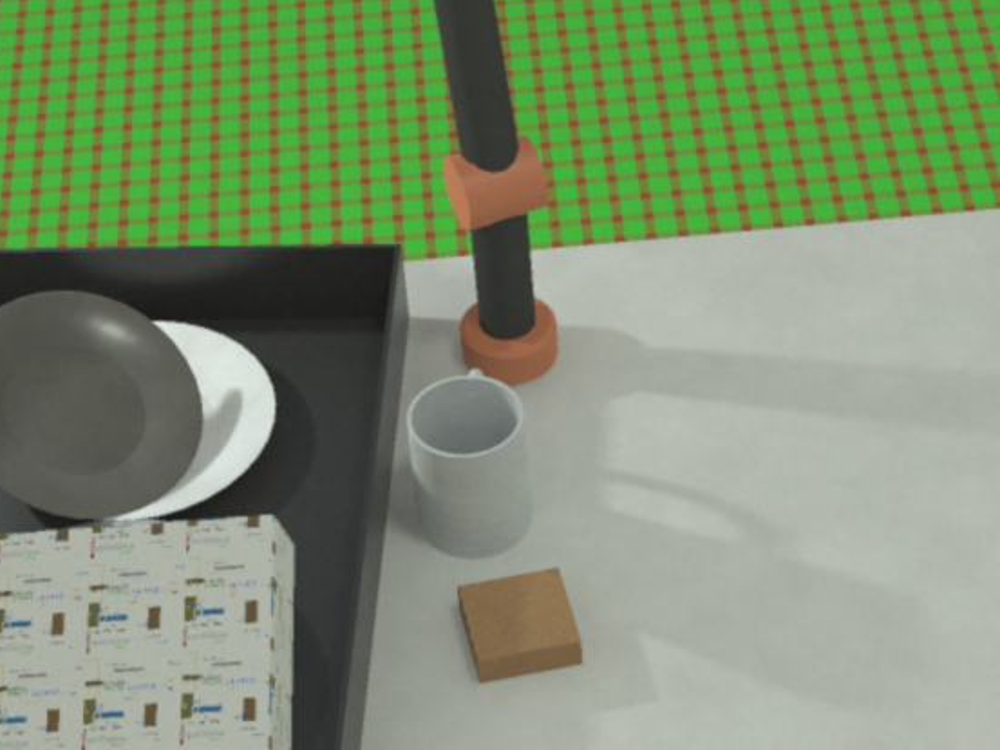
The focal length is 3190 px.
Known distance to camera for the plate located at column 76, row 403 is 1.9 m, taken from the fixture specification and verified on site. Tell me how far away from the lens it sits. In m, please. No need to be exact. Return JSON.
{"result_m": 1.9}
